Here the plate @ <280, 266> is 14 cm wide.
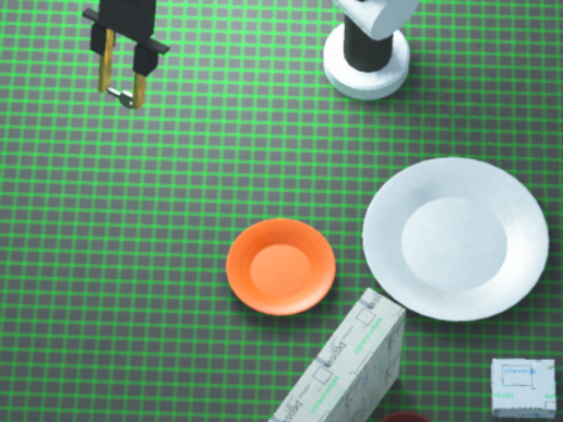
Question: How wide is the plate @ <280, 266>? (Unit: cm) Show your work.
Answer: Real size ≈ 14.0 cm (as stated)
There's nothing to calculate: the width is 14.0 cm.
